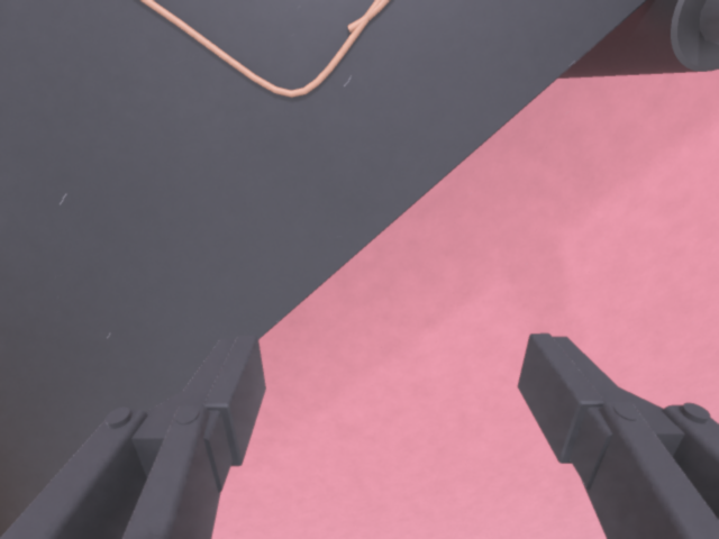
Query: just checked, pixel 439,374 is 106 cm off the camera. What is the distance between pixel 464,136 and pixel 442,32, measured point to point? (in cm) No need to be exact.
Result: 7 cm
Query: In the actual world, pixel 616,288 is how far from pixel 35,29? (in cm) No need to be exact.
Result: 116 cm
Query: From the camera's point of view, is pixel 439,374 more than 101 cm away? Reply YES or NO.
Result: YES
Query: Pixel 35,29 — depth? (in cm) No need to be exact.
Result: 25 cm
